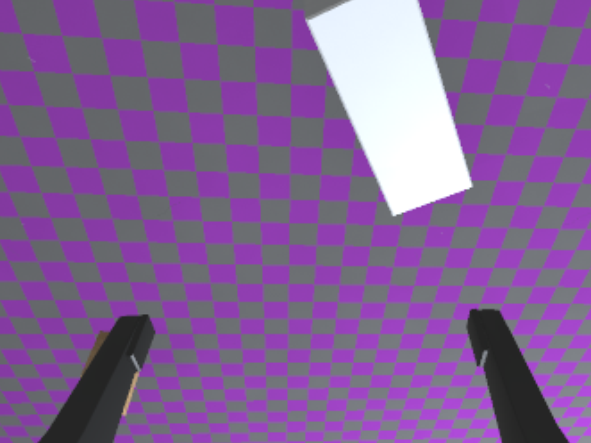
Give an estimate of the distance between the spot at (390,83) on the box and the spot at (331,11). It comes to 3.1 centimeters.
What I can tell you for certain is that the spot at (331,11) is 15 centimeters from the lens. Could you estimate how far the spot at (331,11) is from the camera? 15 centimeters.
